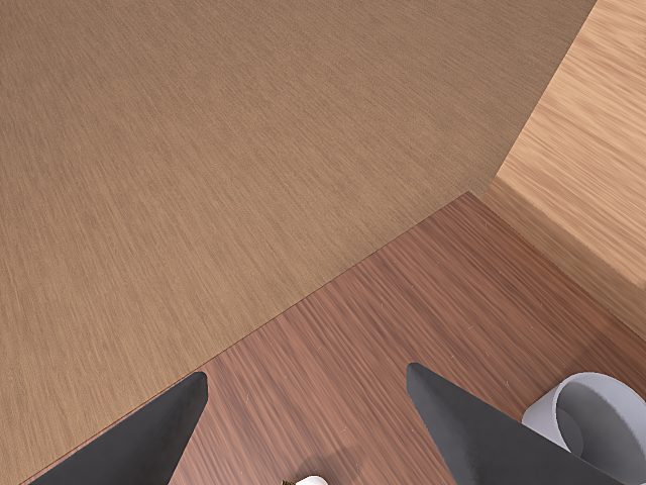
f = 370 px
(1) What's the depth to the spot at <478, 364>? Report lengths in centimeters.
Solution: 42.8 centimetres
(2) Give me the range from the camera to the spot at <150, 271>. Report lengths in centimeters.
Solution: 149.7 centimetres
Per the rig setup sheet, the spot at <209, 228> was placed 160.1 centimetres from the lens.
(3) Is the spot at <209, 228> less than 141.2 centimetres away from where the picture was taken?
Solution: No
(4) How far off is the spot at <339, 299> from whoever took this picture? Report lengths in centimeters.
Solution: 47.1 centimetres
